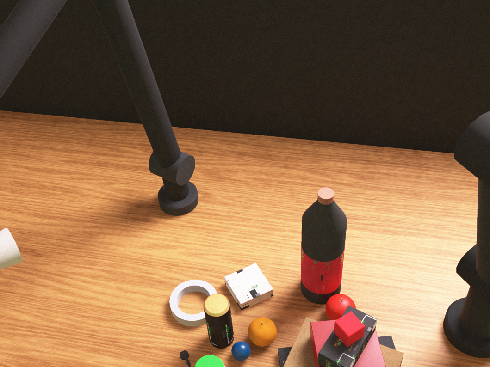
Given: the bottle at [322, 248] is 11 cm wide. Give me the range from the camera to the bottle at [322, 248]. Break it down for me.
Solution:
True size = 11.0 cm, as given
Endpoints: (301, 245), (344, 246)
Apparent size = √((344 − 301)² + (246 − 245)²) = 43 px
Focal length ≈ 630 px
Depth = focal length × true size ÷ apparent size = 630 × 11.0 ÷ 43 = 161.2 cm
